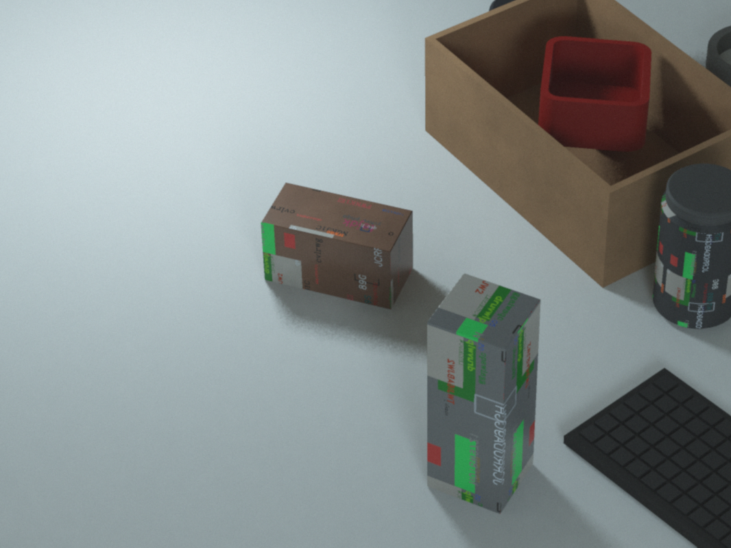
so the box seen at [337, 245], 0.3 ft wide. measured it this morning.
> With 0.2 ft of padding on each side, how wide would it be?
0.7 ft.
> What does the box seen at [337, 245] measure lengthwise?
0.5 ft.
